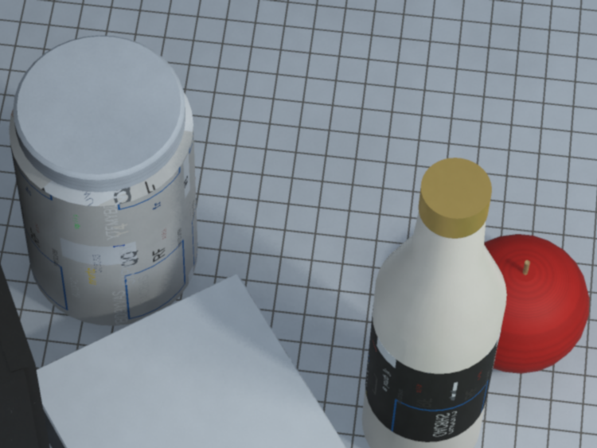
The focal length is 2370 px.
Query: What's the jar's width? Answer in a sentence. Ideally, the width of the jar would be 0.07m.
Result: Edge to edge, the jar spans 0.086m.
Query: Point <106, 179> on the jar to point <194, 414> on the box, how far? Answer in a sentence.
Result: Measured point to point, point <106, 179> on the jar and point <194, 414> on the box are 0.133m apart.
